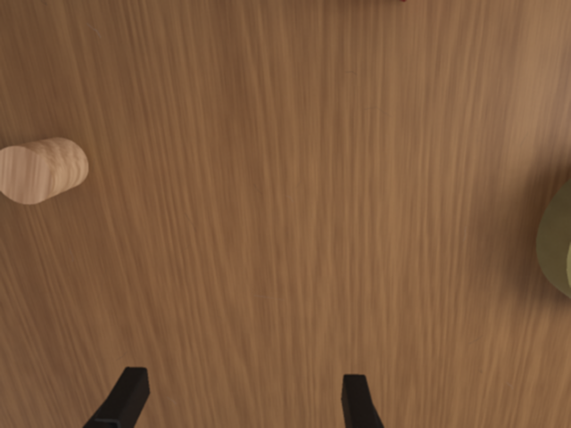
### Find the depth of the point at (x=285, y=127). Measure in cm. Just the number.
18.7

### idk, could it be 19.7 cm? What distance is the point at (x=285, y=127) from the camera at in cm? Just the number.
18.7

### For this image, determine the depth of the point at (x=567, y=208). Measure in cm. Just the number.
18.7

